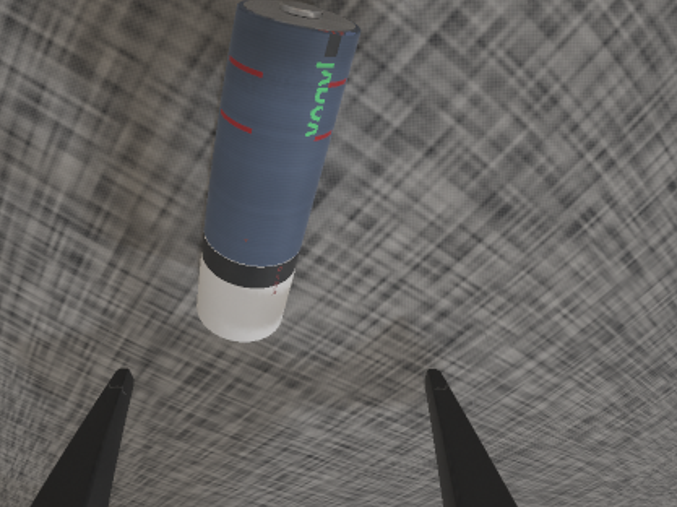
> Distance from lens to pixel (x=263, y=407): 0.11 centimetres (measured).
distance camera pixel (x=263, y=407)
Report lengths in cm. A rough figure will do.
Roughly 16 centimetres. The 0.11 centimetres figure must have the wrong number or unit.
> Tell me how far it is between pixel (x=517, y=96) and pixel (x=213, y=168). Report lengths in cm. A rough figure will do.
6 centimetres.
